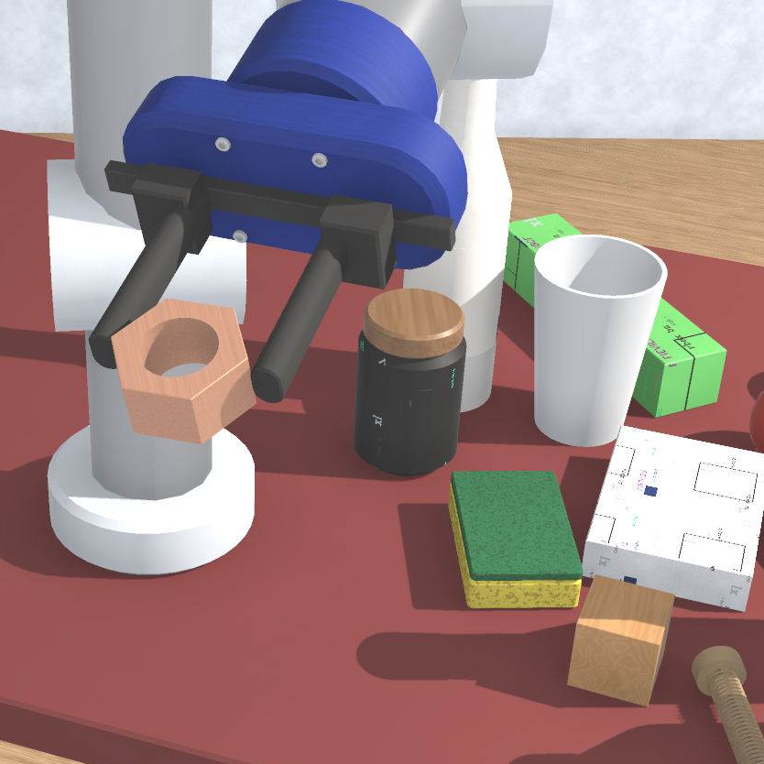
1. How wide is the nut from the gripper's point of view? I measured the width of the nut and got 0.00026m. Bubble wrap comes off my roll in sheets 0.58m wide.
0.00026m can't be right. It looks like about 0.038m.
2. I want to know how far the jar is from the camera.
The jar sits about 0.928m away.
